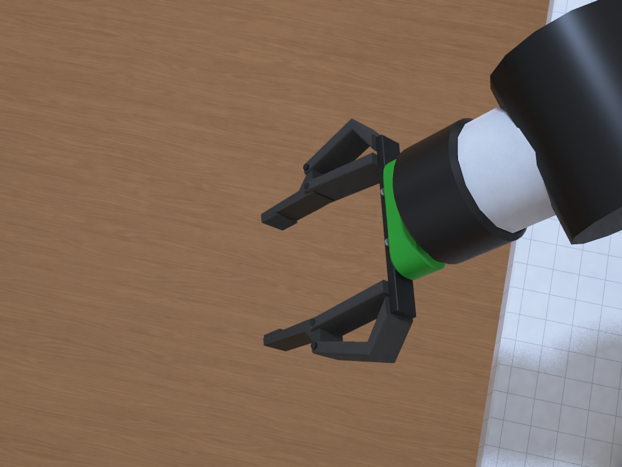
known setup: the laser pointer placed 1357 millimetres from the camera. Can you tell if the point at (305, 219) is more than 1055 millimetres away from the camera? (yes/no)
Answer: yes
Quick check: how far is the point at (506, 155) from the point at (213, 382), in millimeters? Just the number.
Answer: 1091
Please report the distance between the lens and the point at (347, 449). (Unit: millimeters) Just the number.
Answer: 1451
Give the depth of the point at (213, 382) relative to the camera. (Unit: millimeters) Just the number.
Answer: 1482
